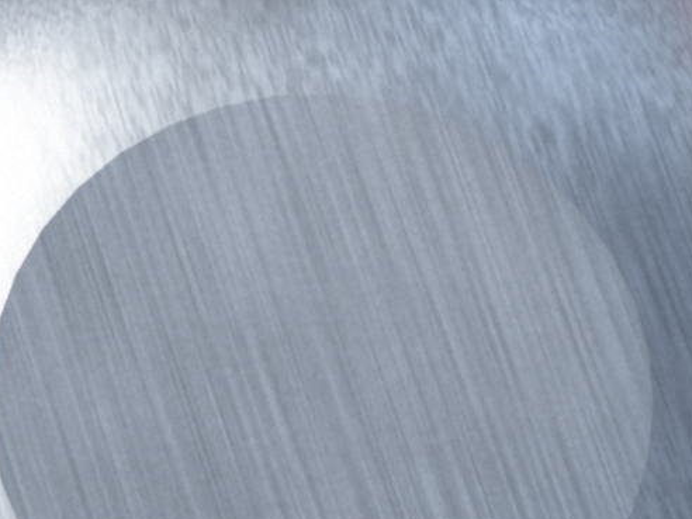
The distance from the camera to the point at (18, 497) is 0.543 metres.
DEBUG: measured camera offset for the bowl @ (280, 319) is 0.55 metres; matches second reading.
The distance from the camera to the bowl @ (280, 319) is 0.55 metres.
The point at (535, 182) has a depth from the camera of 0.557 metres.
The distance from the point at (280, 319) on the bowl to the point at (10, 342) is 0.028 metres.
